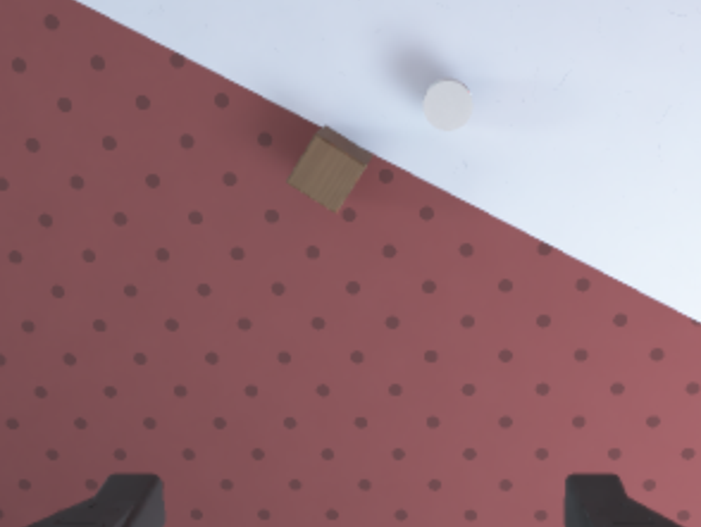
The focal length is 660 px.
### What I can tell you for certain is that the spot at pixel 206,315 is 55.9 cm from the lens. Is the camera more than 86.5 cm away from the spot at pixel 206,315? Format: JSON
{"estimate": false}

